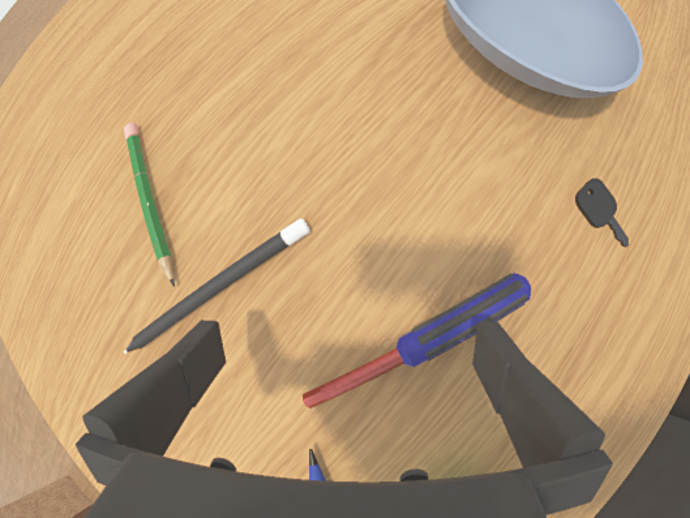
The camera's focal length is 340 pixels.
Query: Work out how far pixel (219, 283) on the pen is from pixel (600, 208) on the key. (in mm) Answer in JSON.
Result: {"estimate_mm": 206}
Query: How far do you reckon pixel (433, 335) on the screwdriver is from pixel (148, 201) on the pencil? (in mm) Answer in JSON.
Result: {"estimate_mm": 166}
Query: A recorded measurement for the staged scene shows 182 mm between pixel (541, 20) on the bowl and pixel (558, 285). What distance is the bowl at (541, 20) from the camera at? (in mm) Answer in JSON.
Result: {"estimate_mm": 166}
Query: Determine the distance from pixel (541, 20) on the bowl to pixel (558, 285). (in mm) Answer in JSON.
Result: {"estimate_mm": 182}
